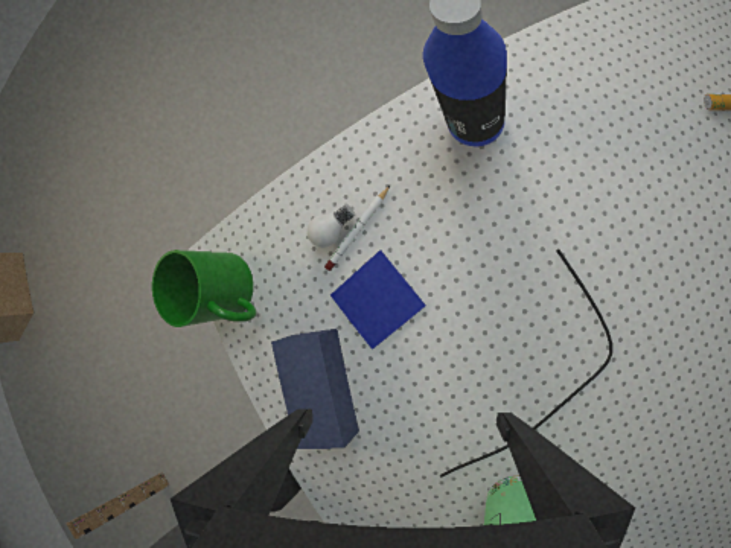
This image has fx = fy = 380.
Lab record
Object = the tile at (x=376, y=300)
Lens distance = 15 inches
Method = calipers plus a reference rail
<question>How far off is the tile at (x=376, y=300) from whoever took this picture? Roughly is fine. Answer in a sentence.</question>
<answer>Along the camera's viewing axis, the tile at (x=376, y=300) is 15 inches out.</answer>
